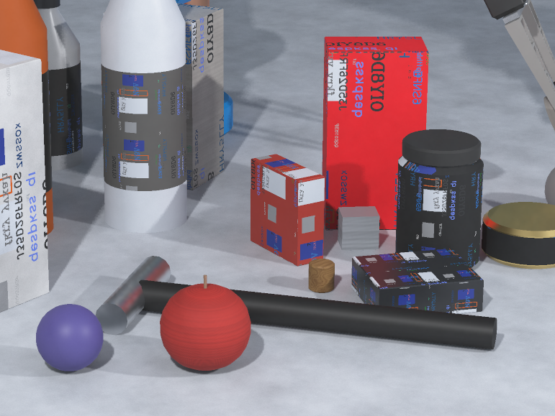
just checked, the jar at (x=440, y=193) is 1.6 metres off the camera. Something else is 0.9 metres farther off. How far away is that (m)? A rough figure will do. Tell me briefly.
Going by the figure you gave, it's 2.5 metres.
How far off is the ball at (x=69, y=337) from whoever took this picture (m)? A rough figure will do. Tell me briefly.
The camera is 1.4 metres from the ball at (x=69, y=337).
